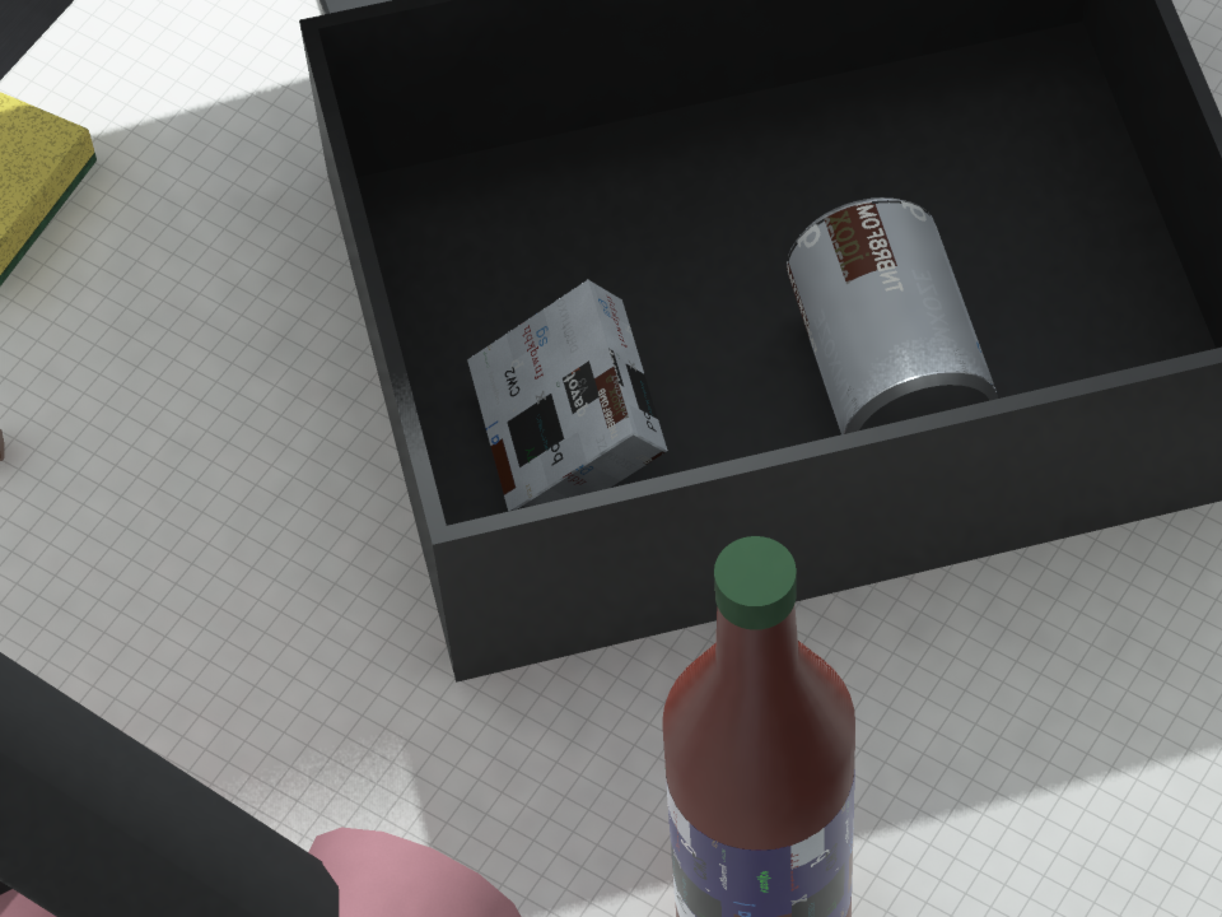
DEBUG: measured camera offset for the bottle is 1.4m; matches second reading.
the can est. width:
0.07m
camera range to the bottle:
1.4m
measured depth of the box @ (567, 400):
1.68m
